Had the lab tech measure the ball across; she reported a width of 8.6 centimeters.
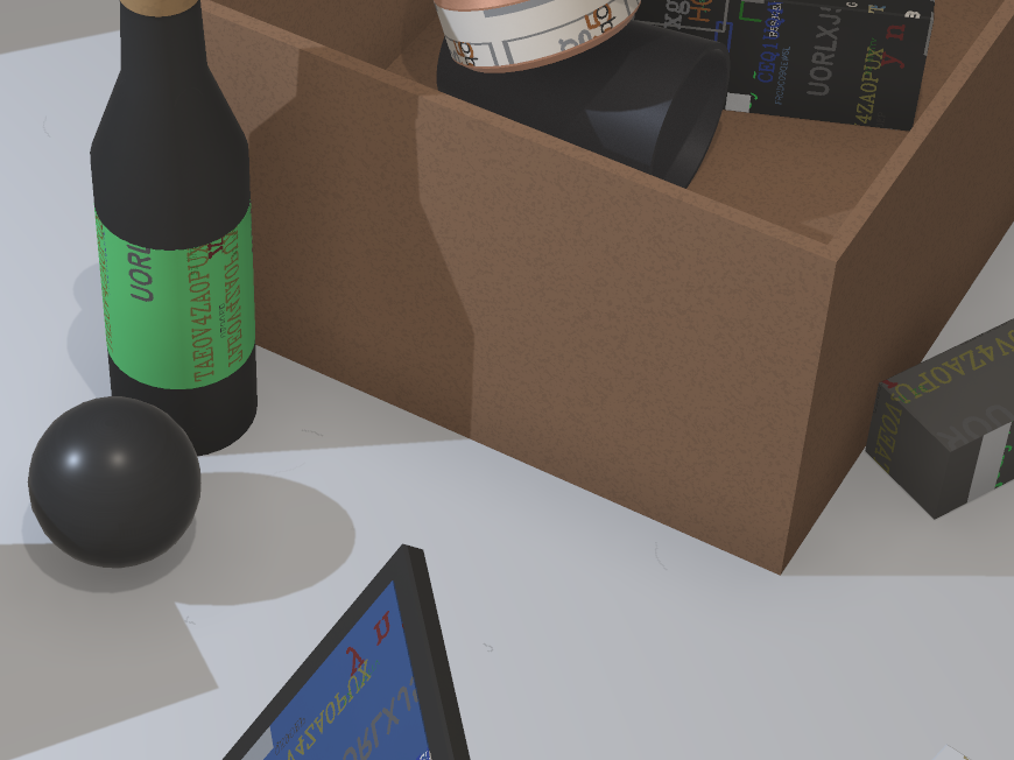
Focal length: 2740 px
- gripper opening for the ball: 8.6 centimeters.
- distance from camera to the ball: 135.7 centimeters.
